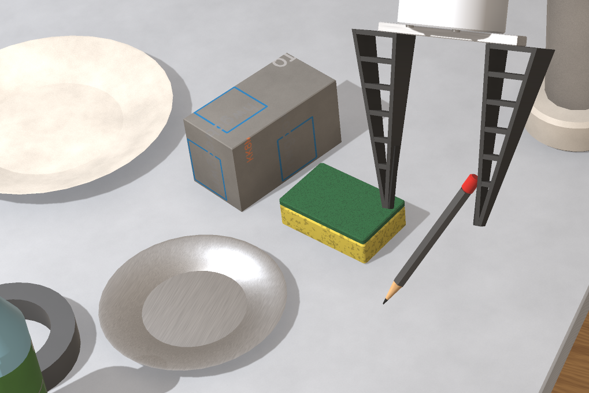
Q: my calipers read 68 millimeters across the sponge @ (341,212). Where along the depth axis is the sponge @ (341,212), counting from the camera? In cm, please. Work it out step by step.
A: Actual size ≈ 6.8 cm (from the question)
Edge pixels: (326, 244), (358, 179)
Apparent size = √((358 − 326)² + (244 − 179)²) = 72 px
Focal length ≈ 1540 px
Distance = focal length × actual size / apparent size = 1540 × 6.8 / 72 = 145.4 cm
